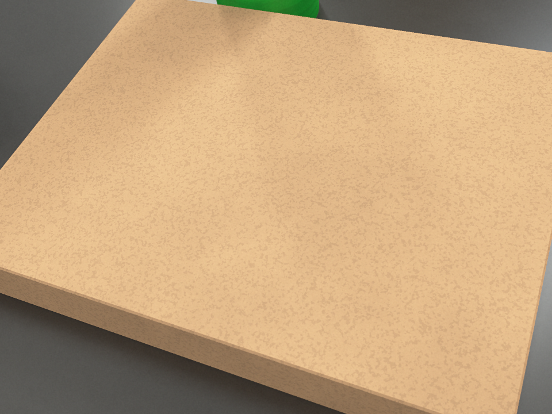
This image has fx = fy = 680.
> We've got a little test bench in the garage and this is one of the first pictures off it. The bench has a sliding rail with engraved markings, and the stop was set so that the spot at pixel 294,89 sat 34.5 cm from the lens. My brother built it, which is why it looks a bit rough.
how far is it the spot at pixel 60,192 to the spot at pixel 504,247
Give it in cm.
19.9 centimetres
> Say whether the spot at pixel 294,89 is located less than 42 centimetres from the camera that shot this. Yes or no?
Yes
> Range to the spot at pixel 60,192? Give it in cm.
31.9 centimetres
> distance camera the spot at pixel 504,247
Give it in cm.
27.5 centimetres
